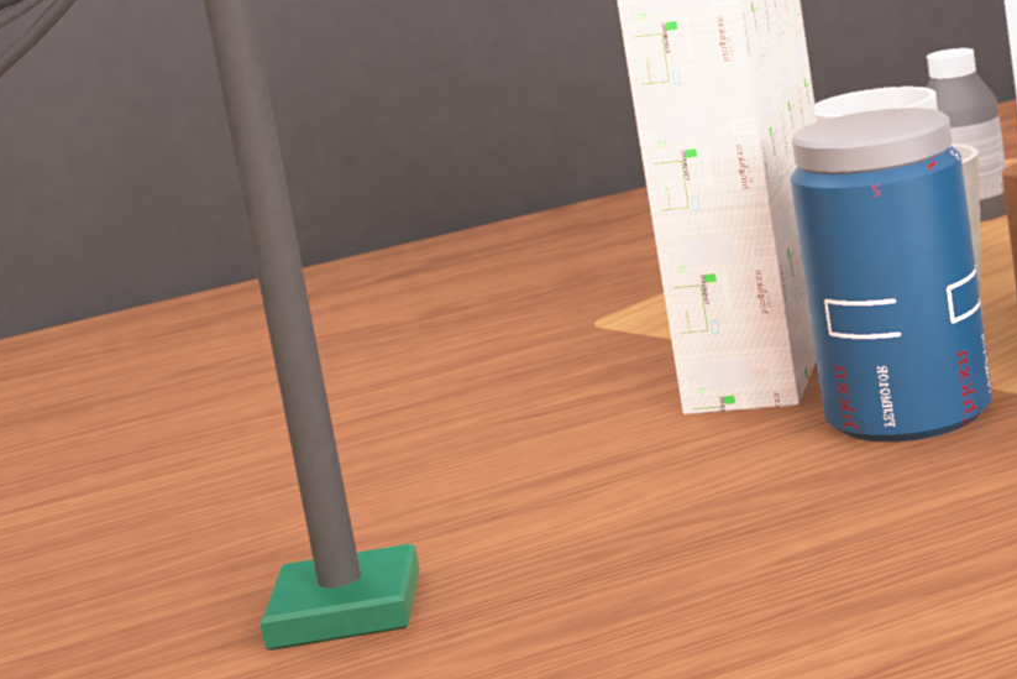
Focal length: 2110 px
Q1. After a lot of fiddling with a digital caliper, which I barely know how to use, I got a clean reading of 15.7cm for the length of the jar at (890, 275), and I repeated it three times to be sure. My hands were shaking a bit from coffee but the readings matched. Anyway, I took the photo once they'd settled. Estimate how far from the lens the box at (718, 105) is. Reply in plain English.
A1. The depth of the box at (718, 105) is 105.2cm.

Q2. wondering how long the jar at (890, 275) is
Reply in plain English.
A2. The true length of the jar at (890, 275), not its pixel size, is 15.7cm.

